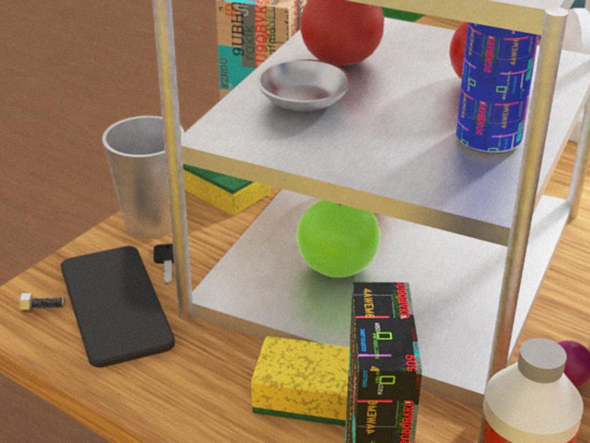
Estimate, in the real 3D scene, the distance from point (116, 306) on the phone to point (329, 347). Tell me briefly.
Looks like 209 mm.
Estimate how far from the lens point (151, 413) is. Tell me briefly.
789 mm.
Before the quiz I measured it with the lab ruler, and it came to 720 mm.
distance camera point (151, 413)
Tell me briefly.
The camera is 720 mm from point (151, 413).
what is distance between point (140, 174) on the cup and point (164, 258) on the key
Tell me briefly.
I get 78 mm.
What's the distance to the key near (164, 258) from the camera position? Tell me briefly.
869 mm.
